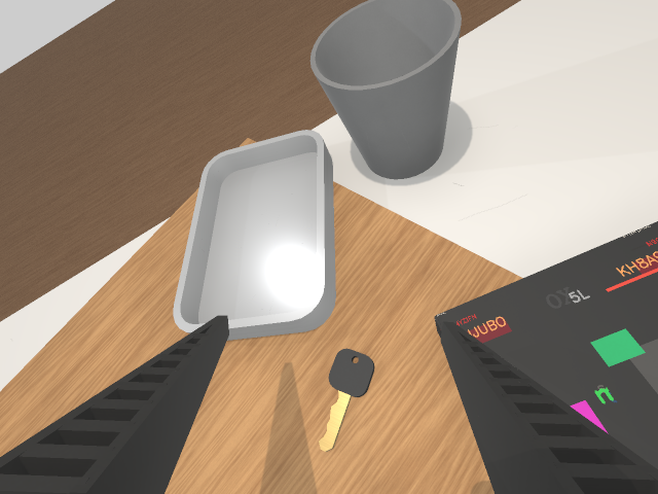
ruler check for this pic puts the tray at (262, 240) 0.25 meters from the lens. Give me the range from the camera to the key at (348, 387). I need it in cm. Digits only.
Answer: 18.4
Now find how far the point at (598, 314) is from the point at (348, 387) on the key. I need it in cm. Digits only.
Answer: 11.6
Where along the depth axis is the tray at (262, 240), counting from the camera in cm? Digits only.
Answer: 25
